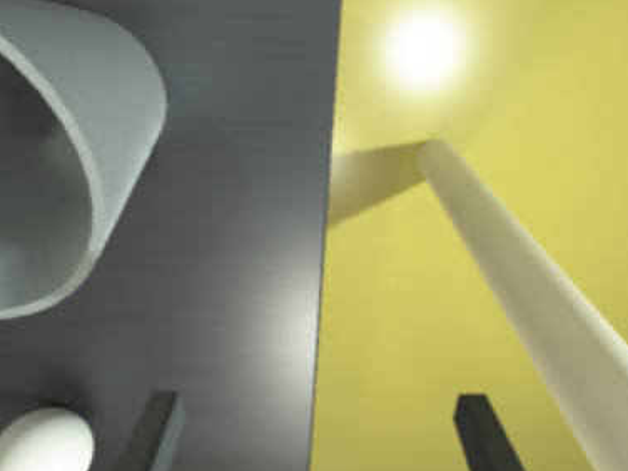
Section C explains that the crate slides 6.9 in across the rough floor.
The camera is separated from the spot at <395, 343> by 52 in.
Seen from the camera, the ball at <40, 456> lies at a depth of 10 in.
